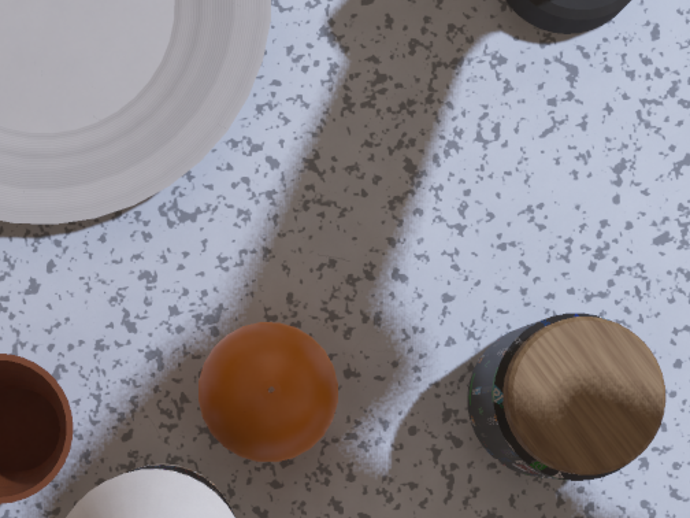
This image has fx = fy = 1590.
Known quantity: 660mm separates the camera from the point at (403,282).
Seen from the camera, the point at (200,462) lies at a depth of 644mm.
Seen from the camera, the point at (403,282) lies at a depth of 660mm.
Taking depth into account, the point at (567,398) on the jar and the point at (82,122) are 228mm apart.
